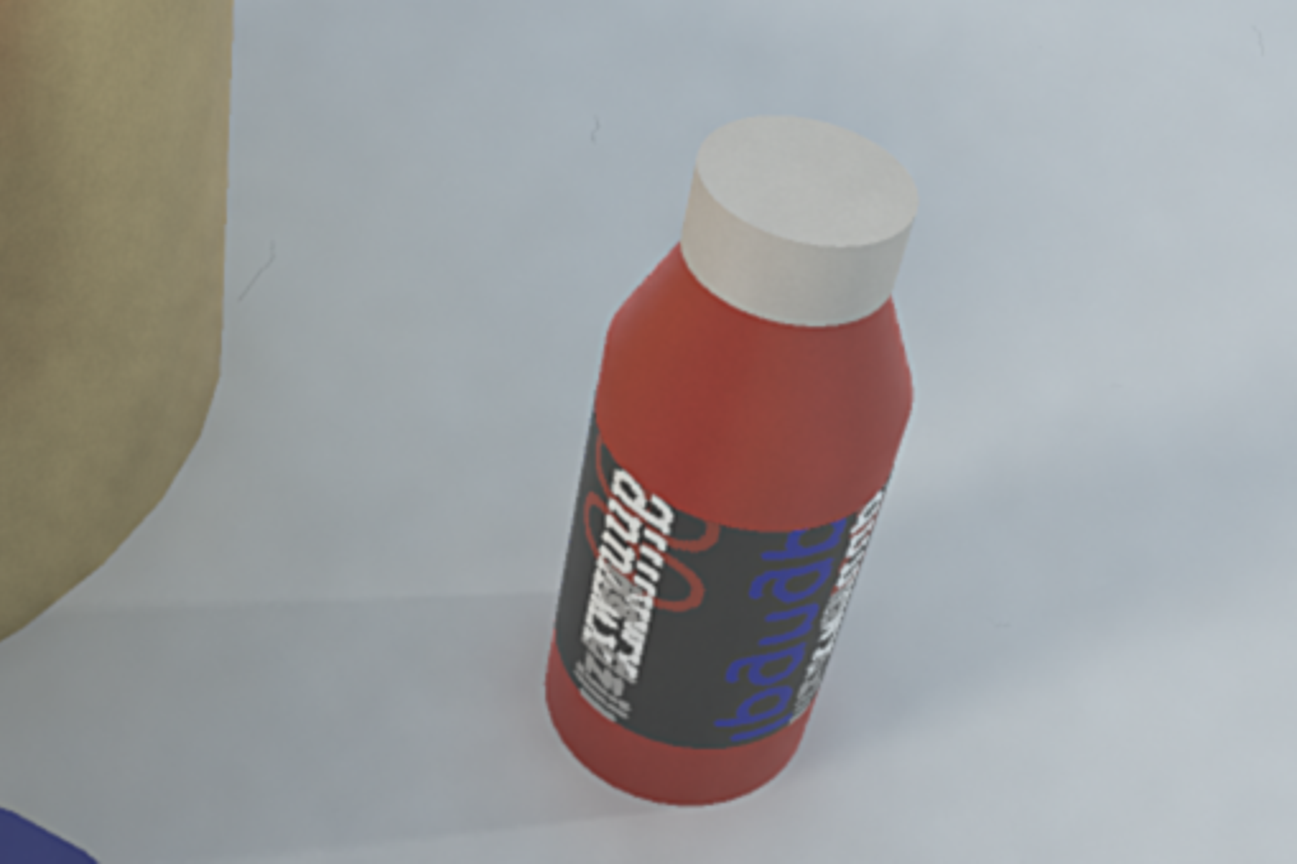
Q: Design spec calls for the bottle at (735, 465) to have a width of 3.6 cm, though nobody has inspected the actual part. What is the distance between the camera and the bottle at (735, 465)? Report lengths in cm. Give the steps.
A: Real size ~ 4.3 cm
Opposite edges: (591, 415), (880, 507)
Size in pixels = sqrt((880 - 591)**2 + (507 - 415)**2) = 303 px
Focal length ~ 1630 px
Distance = focal length * real size / size in pixels = 1630 * 4.3 / 303 = 23.1 cm
